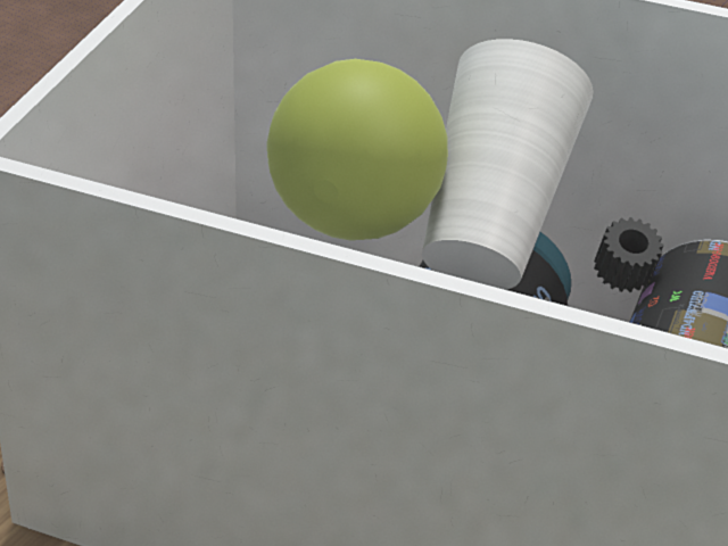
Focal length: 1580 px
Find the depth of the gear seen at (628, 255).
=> Around 76.2 cm.
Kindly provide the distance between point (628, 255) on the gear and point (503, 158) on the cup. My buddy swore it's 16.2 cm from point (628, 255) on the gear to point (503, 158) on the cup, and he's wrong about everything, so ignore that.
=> It comes to 9.7 cm.
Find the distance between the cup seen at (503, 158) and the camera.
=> Looks like 70.5 cm.
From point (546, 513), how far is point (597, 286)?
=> Just about 26.6 cm.
